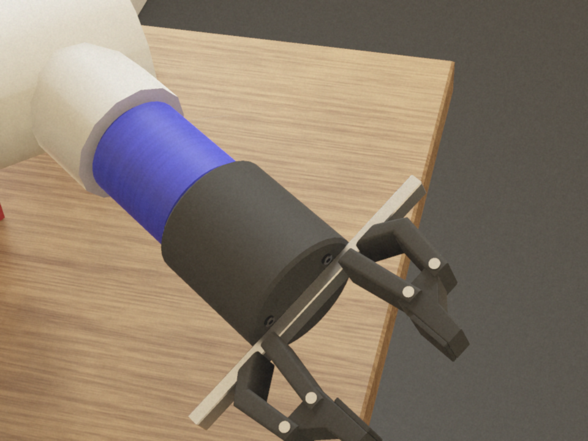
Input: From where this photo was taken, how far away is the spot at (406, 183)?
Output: 18.3 inches
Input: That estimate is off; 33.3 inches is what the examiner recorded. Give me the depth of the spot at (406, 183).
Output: 33.3 inches
